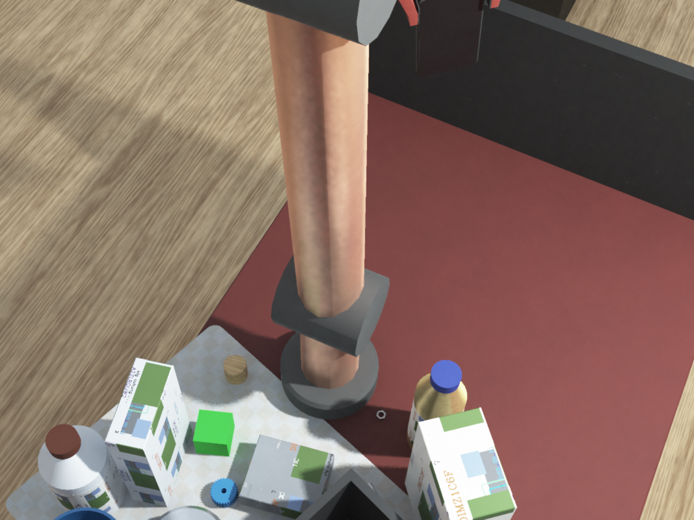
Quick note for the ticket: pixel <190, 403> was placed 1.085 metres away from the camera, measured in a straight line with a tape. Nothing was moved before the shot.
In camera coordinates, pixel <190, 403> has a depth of 1.085 metres.
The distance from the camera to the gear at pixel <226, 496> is 1.015 metres.
